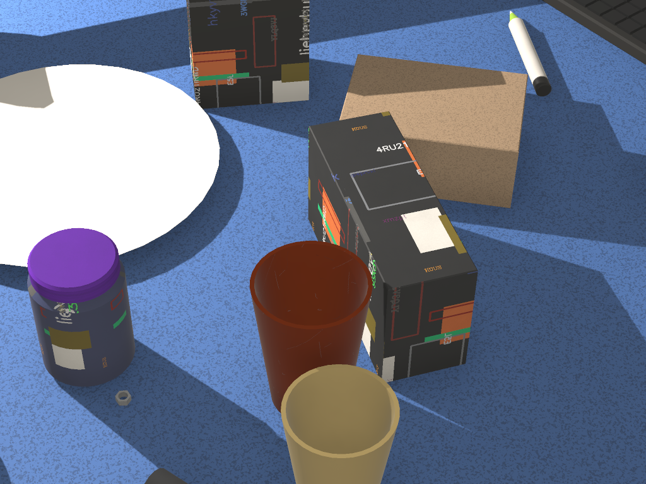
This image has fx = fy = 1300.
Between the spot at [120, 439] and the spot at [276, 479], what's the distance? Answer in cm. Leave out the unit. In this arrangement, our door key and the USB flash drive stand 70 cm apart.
11.3

